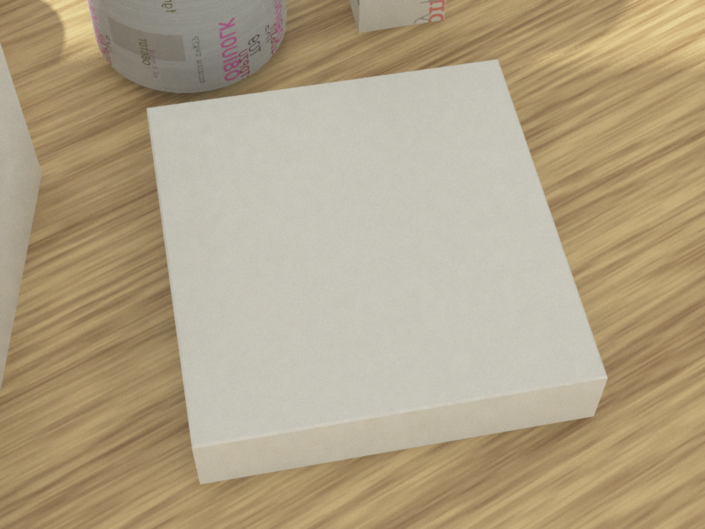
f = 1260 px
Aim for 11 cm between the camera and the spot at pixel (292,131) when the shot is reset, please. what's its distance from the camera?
45.1 cm.

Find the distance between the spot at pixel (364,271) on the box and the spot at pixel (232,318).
4.7 cm.

